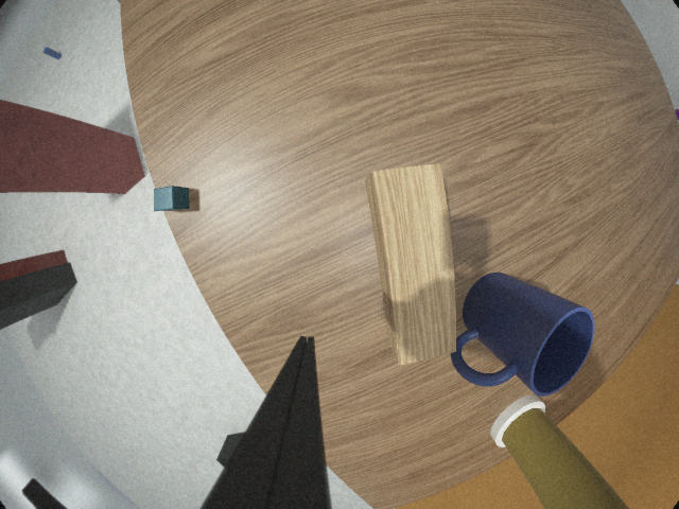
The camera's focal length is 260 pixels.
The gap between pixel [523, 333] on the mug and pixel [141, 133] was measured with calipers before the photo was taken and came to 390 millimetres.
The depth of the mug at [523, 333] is 143 millimetres.
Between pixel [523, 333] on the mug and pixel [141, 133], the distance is 390 millimetres.
